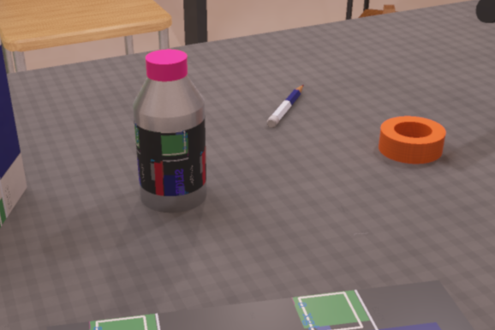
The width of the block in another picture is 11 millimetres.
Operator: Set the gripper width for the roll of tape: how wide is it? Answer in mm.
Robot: Approx. 52 millimetres
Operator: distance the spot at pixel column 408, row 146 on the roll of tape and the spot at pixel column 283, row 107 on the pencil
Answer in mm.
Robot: Approx. 137 millimetres
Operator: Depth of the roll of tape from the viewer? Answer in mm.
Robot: Approx. 600 millimetres
